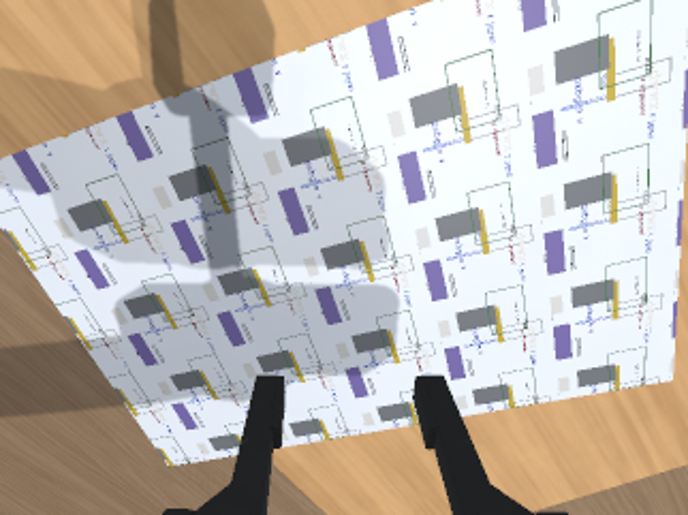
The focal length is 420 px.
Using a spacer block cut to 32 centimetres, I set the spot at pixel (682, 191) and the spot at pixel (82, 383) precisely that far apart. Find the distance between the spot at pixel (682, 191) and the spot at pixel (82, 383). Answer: 32 centimetres.
